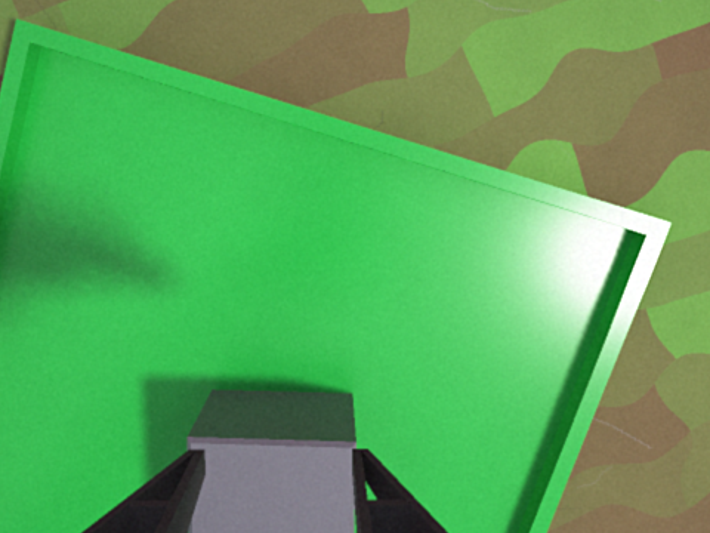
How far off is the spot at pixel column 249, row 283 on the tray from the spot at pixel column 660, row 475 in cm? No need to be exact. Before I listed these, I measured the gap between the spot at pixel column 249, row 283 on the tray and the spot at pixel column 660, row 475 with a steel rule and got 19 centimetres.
19 centimetres
